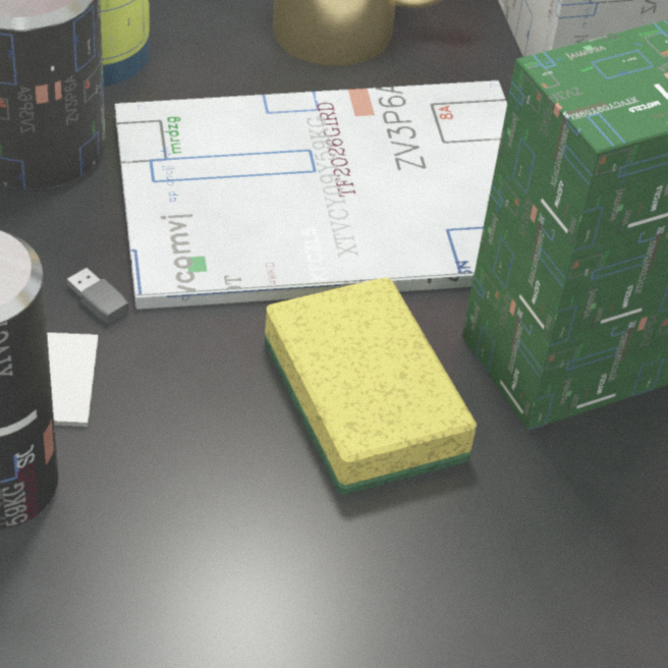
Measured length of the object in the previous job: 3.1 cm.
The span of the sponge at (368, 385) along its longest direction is 9.6 cm.
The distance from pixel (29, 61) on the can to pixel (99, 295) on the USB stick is 11.6 cm.
